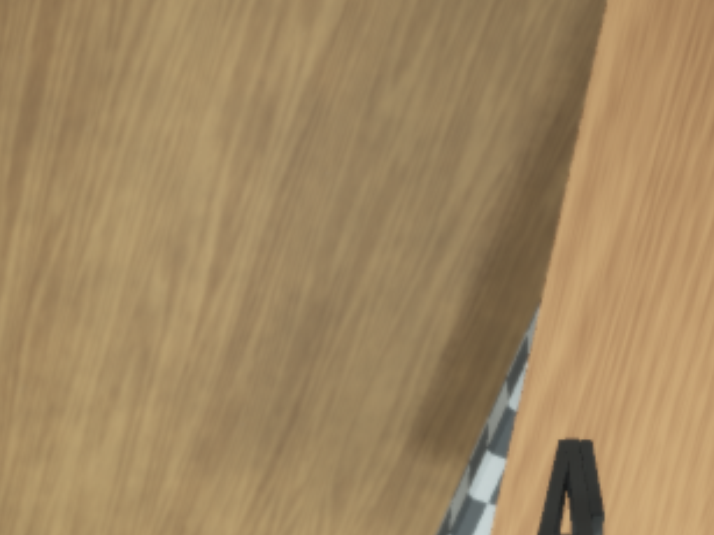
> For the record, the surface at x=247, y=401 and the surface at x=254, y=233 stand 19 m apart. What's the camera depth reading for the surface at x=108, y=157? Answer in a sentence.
That's 98.6 cm.
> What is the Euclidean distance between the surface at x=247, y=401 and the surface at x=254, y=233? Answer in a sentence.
19 m can't be right. It looks like about 19.2 cm.
